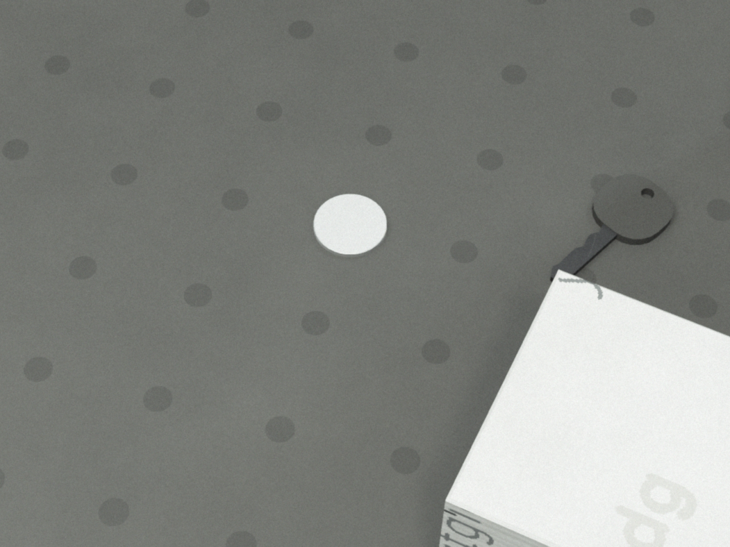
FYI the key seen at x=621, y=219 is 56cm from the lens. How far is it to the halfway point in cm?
28cm.
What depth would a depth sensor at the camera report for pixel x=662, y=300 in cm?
55cm.
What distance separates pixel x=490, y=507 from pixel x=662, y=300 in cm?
16cm.
